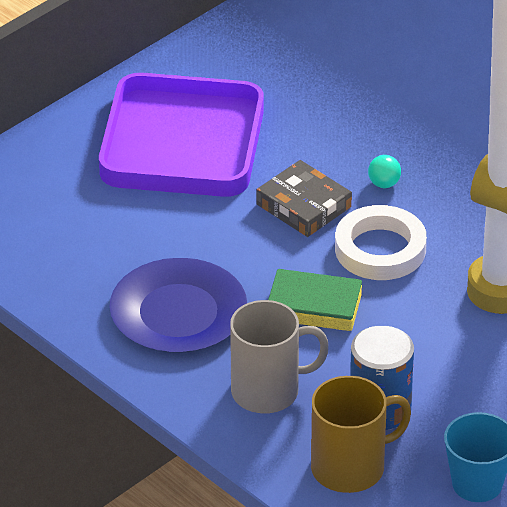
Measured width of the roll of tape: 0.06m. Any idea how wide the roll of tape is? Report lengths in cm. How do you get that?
True size: about 6.0 cm (your figure)
Answer: 6.0 cm
